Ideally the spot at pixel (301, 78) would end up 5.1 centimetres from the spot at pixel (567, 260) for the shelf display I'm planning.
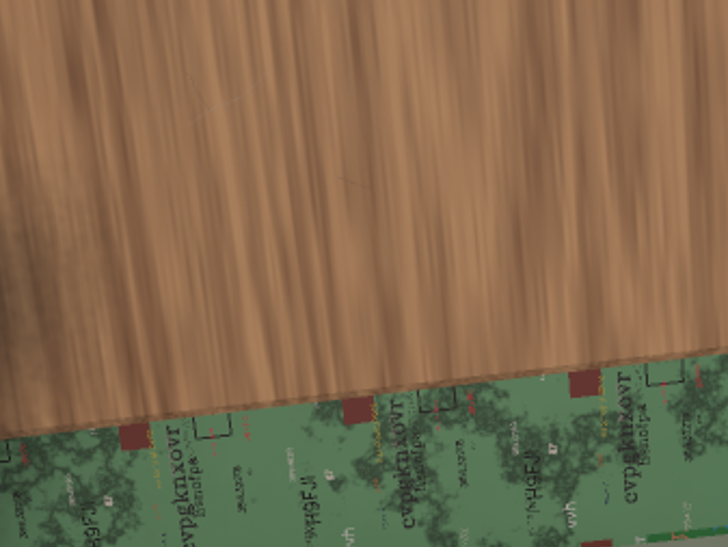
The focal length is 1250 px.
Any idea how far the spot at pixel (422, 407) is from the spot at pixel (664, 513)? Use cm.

I get 21.3 centimetres.

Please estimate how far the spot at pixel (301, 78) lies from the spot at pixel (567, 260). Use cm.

Around 5.9 centimetres.

